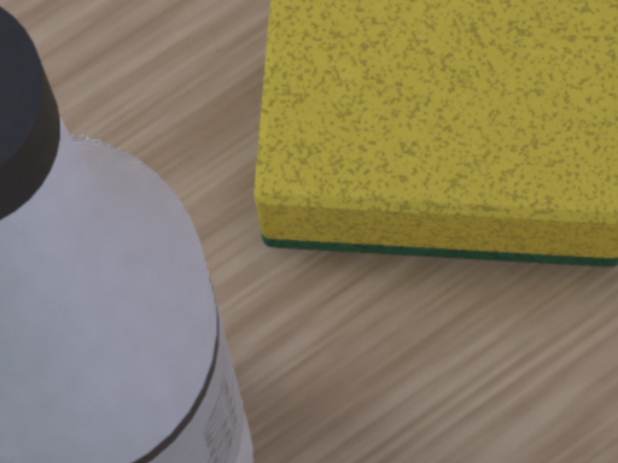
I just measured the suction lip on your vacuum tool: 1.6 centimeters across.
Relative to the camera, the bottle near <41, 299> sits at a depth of 34.6 centimeters.
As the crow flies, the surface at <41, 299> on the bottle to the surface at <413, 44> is 18.8 centimeters.
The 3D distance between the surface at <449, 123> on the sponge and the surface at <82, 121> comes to 9.8 centimeters.
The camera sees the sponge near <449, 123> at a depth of 50.7 centimeters.
